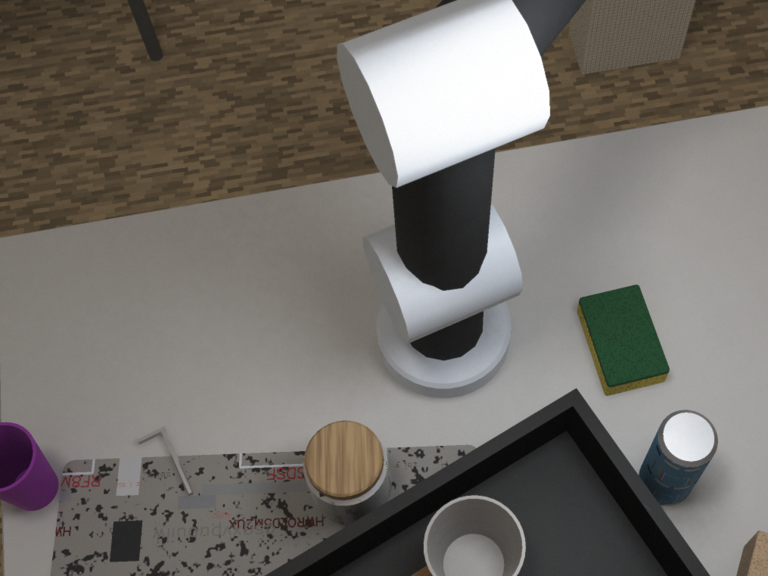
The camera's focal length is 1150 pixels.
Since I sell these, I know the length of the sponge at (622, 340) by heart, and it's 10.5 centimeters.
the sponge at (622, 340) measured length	10.5 centimeters
